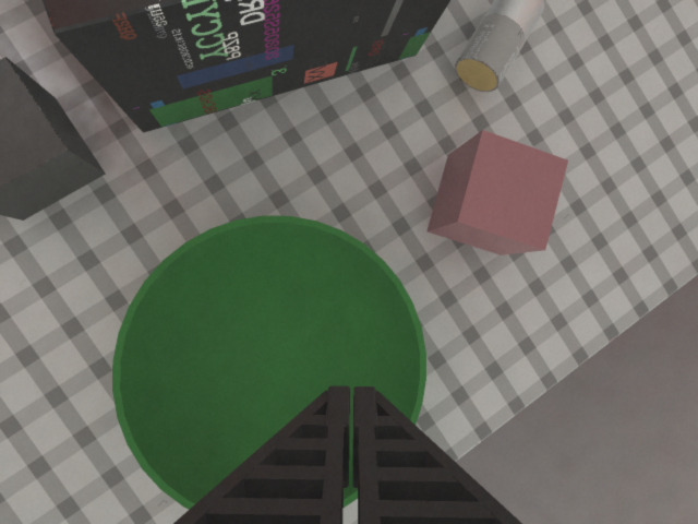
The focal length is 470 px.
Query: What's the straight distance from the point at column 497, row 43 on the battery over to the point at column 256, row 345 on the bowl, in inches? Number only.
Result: 7.7
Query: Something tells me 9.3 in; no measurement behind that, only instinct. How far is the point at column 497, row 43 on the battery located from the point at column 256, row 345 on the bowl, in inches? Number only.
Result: 7.7
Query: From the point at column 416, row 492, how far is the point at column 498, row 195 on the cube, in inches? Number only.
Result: 6.3
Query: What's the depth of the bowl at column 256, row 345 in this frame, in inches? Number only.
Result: 9.4
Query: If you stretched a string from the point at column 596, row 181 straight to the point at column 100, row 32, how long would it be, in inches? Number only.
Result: 10.1
